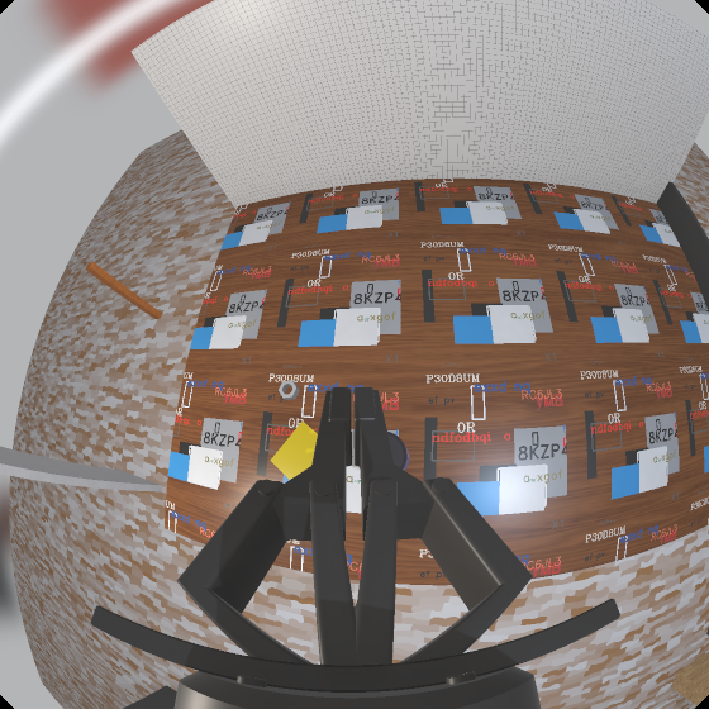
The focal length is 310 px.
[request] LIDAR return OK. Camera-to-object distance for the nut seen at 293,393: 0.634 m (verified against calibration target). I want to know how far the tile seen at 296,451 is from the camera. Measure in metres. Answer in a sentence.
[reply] The camera sees the tile seen at 296,451 at a depth of 0.603 m.
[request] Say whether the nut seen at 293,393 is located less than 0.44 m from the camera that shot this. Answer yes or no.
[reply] No.
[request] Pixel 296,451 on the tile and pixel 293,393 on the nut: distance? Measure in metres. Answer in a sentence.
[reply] The distance from pixel 296,451 on the tile to pixel 293,393 on the nut is 0.123 m.
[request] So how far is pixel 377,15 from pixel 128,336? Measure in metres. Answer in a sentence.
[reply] The segment joining pixel 377,15 and pixel 128,336 has a length of 2.759 m.
